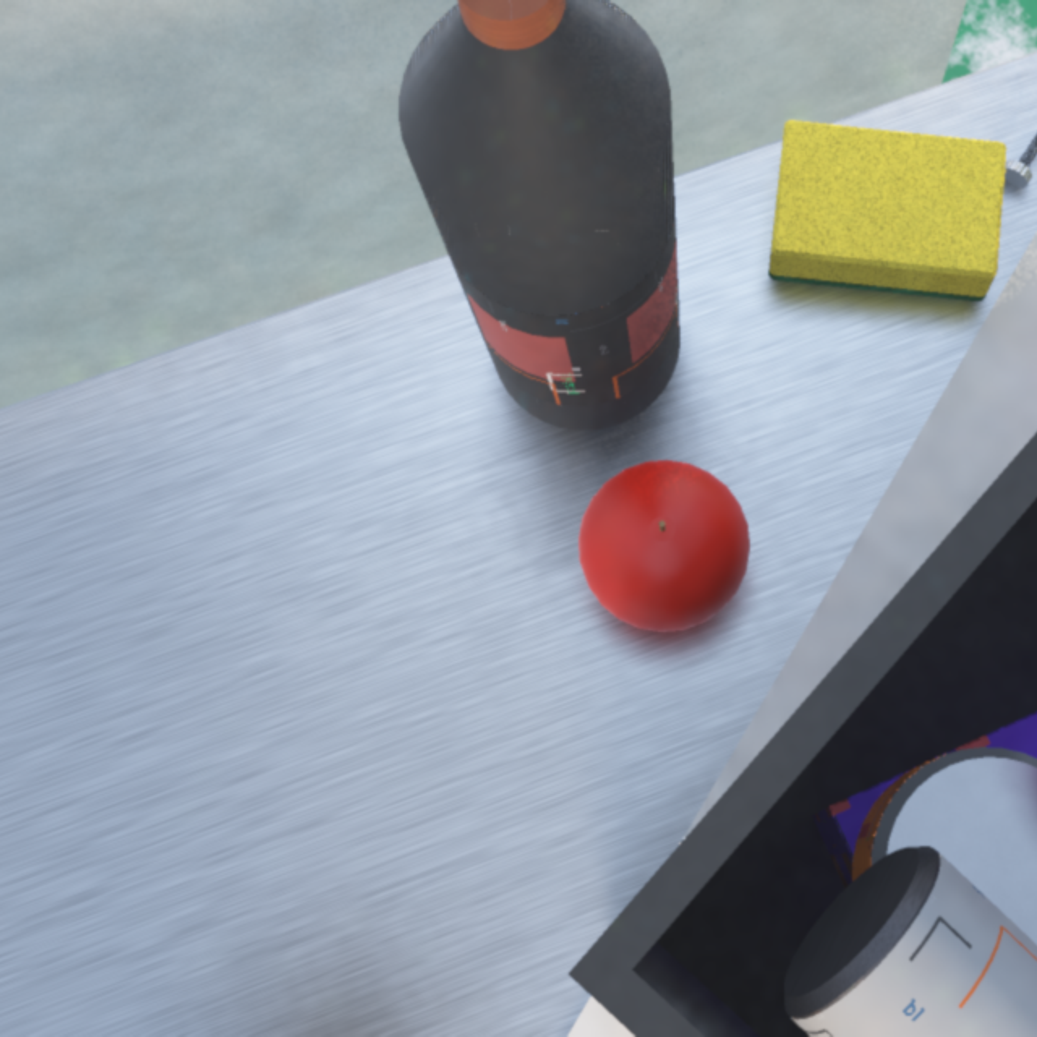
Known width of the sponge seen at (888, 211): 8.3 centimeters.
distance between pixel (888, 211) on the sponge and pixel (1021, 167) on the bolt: 6.1 centimeters
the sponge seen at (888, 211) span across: 8.3 centimeters
